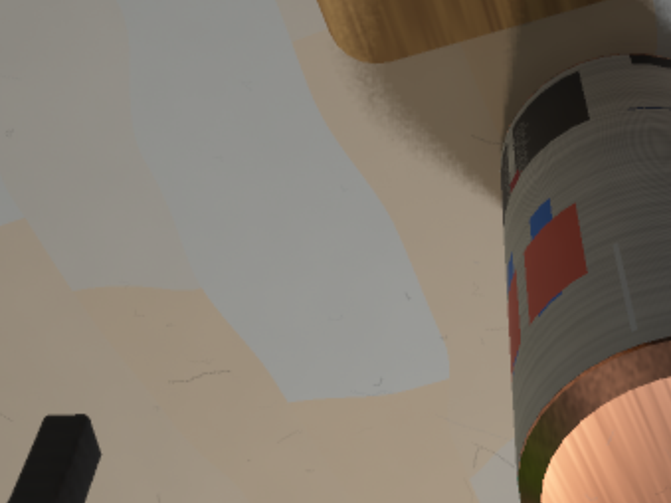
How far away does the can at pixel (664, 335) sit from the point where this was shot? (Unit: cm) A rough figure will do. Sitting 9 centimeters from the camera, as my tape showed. 9
